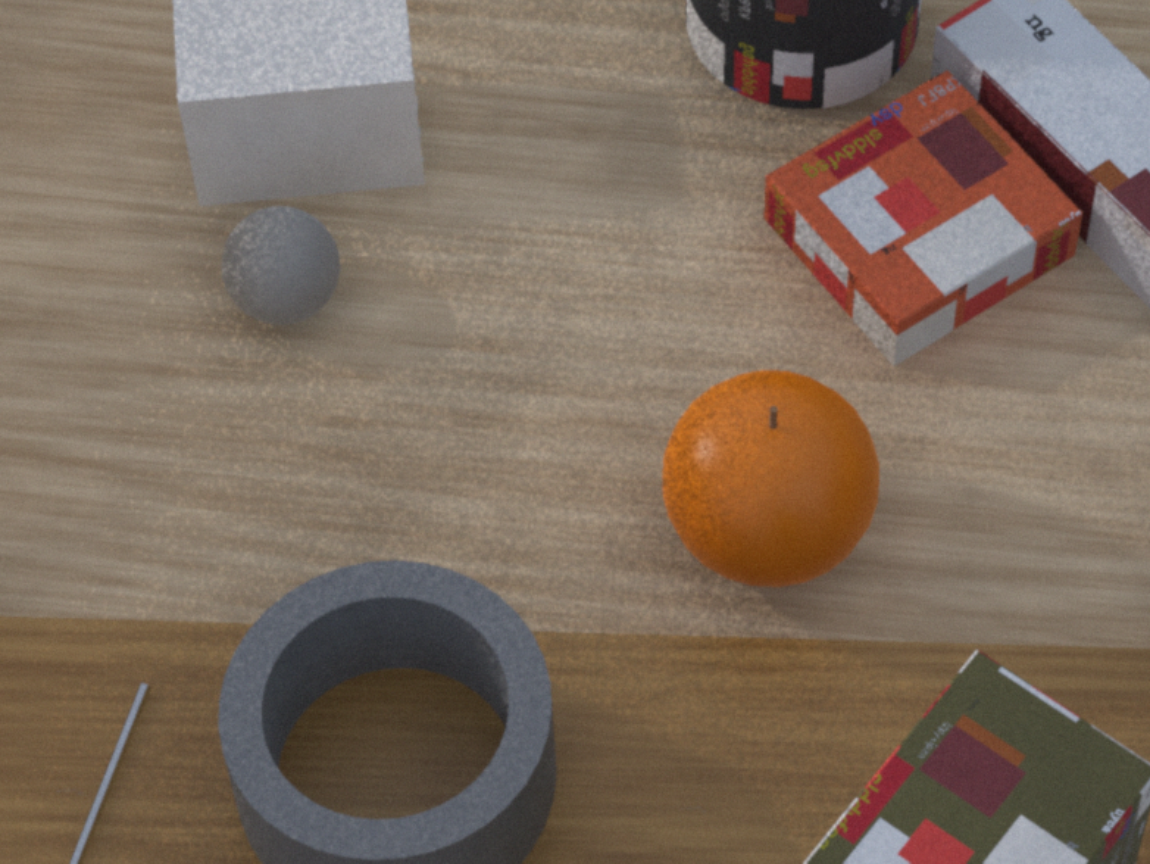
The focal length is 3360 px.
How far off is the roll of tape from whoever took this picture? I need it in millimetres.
About 1073 mm.
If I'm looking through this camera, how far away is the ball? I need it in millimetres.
About 1135 mm.
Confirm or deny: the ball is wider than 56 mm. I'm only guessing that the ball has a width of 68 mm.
No.
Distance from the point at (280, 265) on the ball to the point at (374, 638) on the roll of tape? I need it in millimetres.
About 140 mm.
